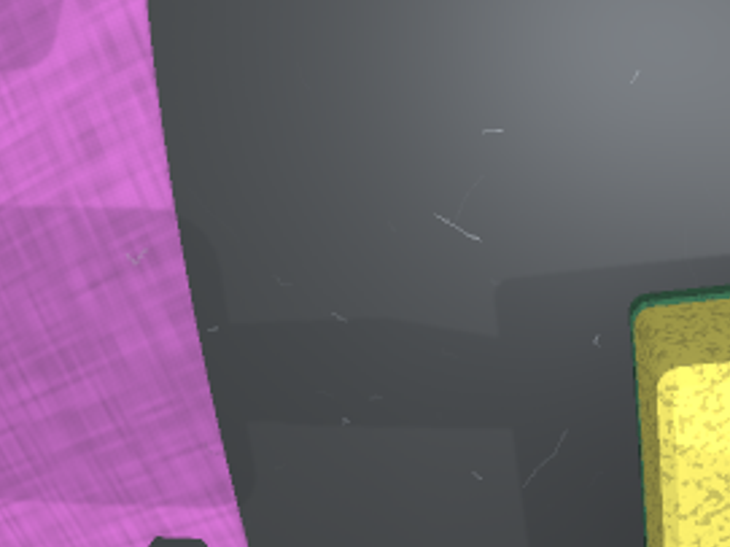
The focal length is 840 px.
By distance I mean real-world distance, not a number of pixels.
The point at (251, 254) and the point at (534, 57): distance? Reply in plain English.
I get 5.7 cm.
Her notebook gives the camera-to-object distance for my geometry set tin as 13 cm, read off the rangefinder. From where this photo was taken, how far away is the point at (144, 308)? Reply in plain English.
Close to 15.2 cm.
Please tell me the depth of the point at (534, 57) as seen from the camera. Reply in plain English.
Estimated at 12.6 cm.
